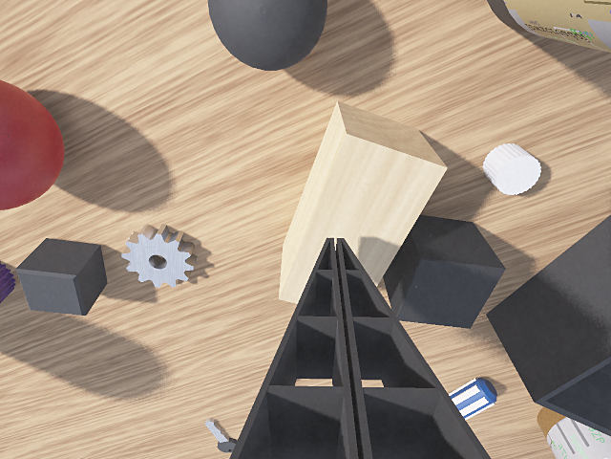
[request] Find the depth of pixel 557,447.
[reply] 277 mm
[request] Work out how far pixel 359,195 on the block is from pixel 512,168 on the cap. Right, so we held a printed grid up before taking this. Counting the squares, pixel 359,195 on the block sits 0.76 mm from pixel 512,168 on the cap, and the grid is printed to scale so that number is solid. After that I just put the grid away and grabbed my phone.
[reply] It looks closer to 76 mm, so I'd double-check that 0.76 mm.
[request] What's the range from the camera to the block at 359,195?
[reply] 139 mm
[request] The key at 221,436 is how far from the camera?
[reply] 311 mm
